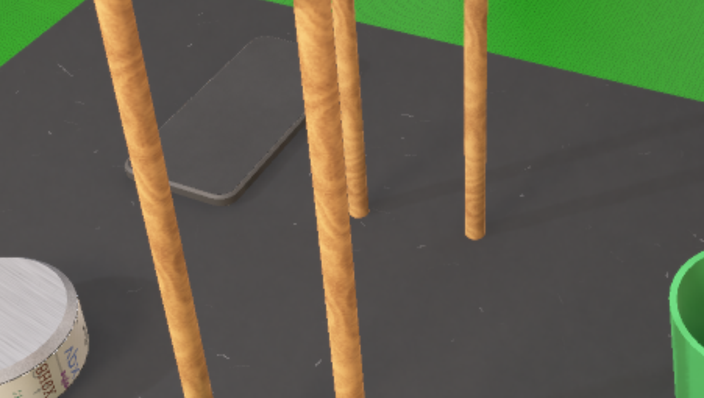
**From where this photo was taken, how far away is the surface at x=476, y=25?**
About 0.55 m

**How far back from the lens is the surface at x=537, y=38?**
About 2.273 m

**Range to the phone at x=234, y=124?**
About 0.716 m

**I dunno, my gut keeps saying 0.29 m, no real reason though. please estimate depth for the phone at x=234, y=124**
About 0.716 m

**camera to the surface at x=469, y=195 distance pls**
About 0.62 m

